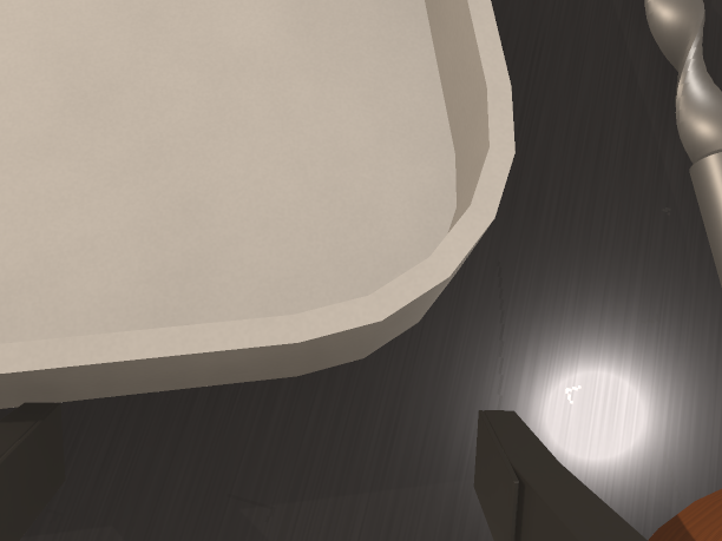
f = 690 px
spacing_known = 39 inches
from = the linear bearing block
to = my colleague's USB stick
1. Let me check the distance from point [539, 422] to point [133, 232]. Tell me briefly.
Estimated: 3.4 inches.
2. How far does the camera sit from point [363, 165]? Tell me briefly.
That's 5.6 inches.
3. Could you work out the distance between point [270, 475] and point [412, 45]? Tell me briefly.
About 3.8 inches, straight-line.
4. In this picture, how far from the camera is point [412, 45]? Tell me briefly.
The depth is 6 inches.
